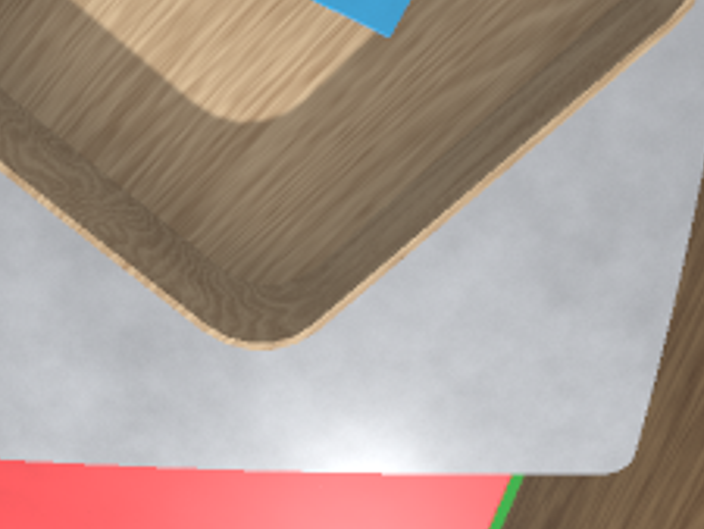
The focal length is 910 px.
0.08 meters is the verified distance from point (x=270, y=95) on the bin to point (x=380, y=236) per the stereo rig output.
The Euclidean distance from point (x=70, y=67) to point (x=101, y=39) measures 0.02 meters.
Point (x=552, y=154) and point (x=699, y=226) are 0.7 meters apart.
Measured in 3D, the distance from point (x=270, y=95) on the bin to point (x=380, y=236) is 0.08 meters.
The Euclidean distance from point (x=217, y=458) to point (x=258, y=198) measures 0.17 meters.
